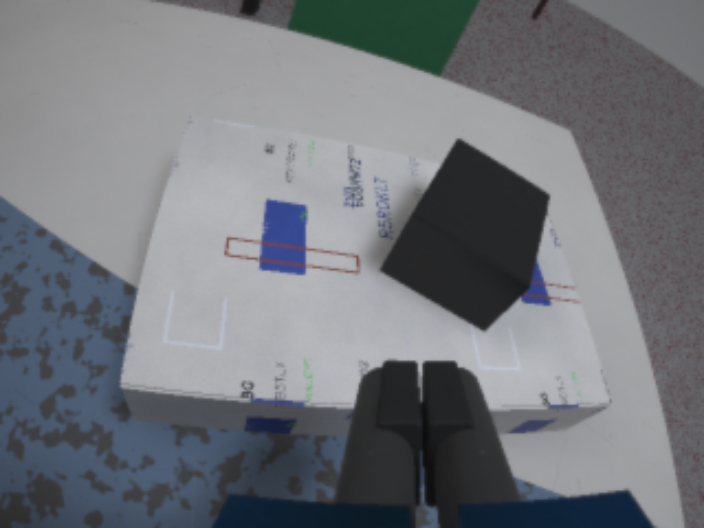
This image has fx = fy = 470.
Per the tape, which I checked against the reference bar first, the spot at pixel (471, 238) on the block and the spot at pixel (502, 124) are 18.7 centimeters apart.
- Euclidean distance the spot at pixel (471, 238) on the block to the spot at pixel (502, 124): 18.7 centimeters
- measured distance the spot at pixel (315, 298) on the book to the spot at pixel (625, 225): 131.5 centimeters
